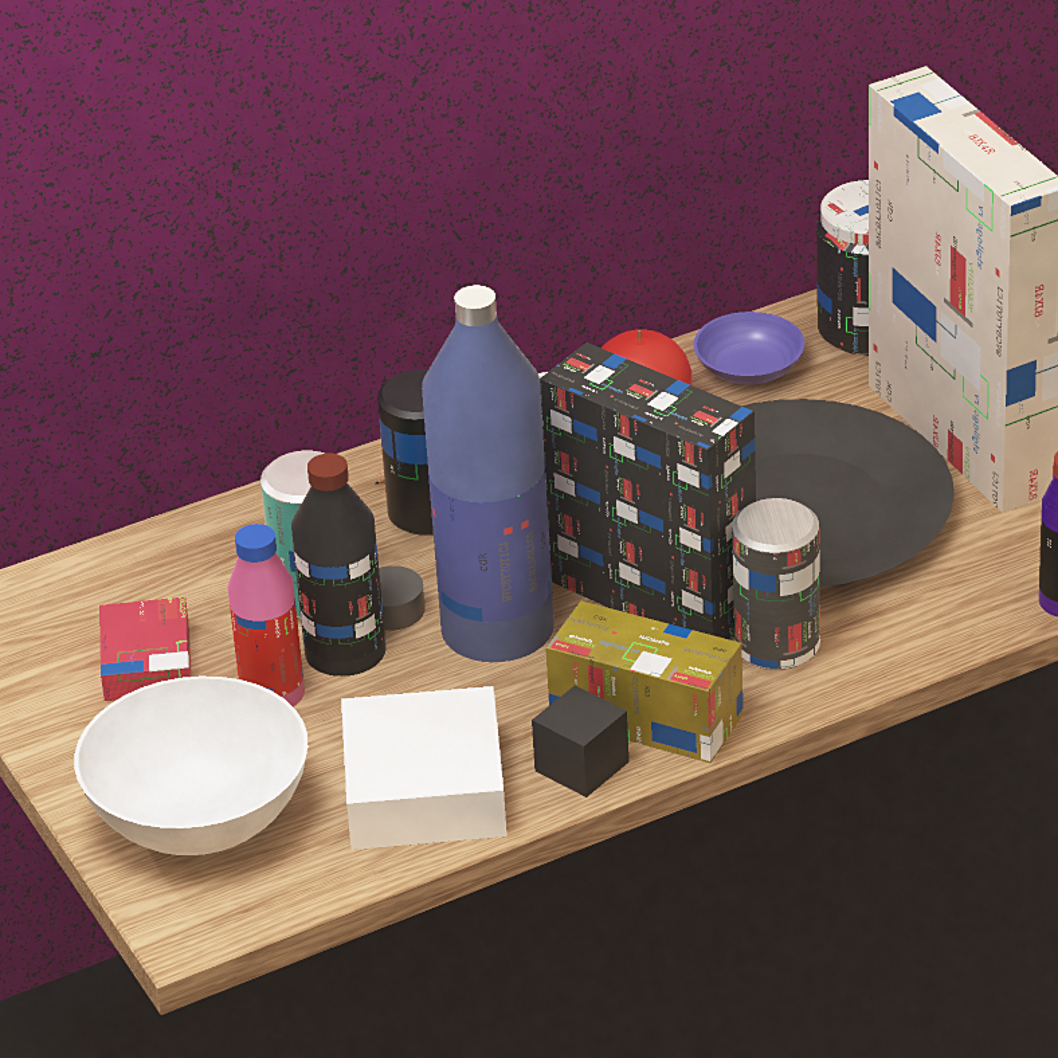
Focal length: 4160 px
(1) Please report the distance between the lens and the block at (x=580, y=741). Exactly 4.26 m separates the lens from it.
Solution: 4.26 m
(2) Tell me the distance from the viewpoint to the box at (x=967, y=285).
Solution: roughly 4.56 m
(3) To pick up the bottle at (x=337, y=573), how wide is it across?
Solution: roughly 0.09 m
